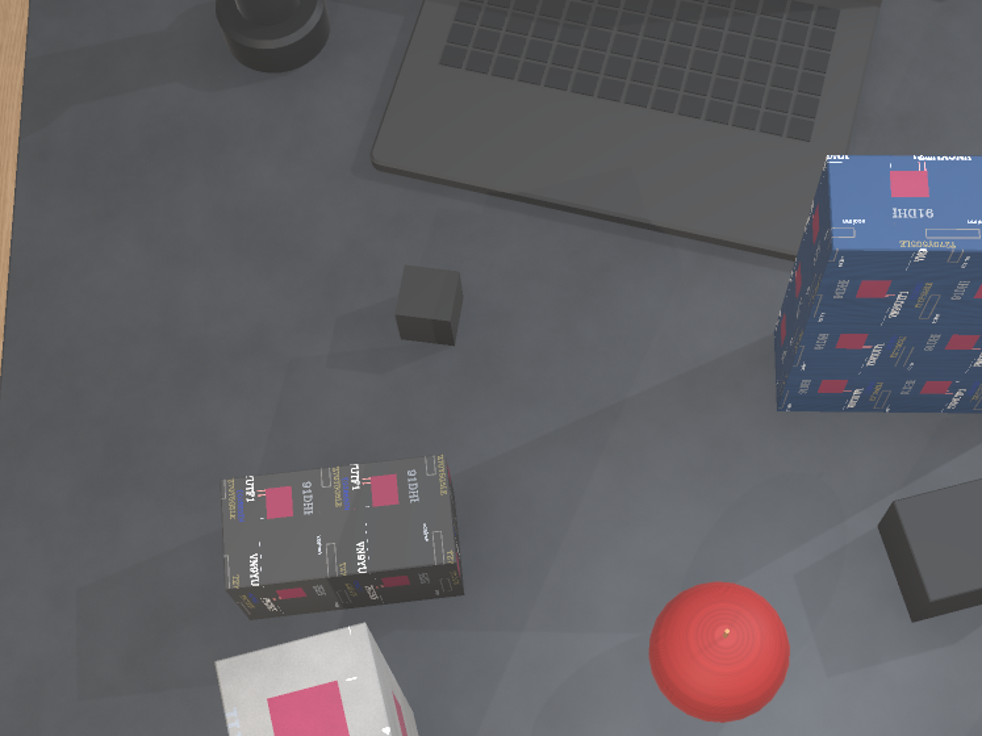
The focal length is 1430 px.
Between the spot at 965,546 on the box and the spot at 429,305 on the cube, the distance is 362 mm.
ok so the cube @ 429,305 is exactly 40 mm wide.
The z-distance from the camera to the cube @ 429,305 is 904 mm.
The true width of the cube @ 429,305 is 40 mm.
